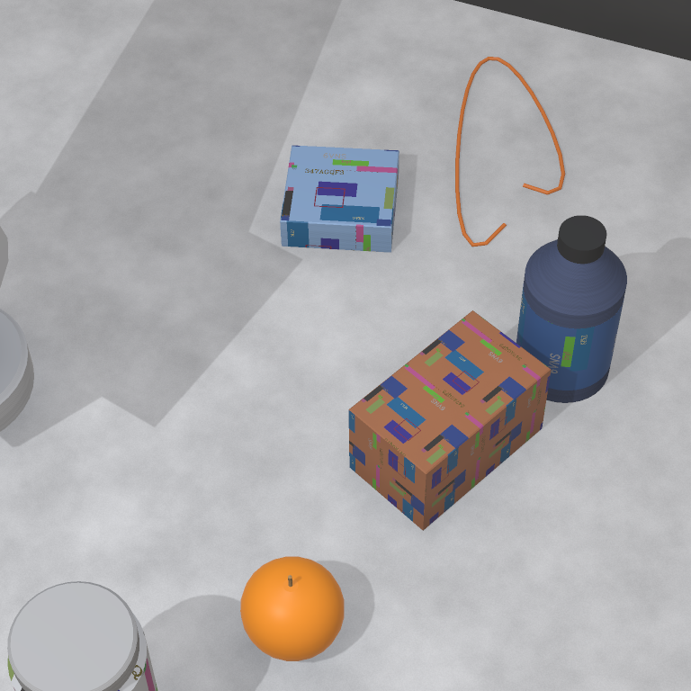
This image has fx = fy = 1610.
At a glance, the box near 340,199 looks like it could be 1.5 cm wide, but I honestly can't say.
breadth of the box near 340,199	8.4 cm
